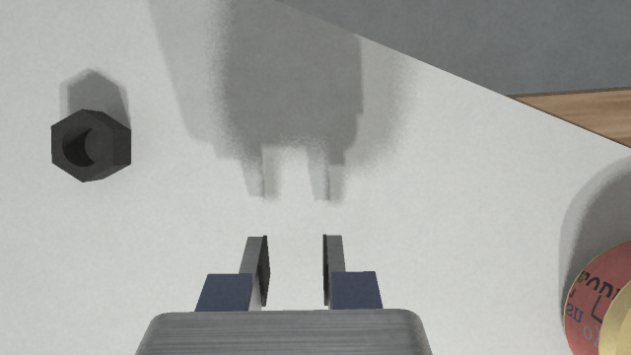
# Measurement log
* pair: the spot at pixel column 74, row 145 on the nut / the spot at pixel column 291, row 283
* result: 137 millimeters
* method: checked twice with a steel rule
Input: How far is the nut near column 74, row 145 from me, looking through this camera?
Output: 195 millimeters
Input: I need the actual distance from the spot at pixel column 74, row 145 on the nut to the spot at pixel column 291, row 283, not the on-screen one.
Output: 137 millimeters
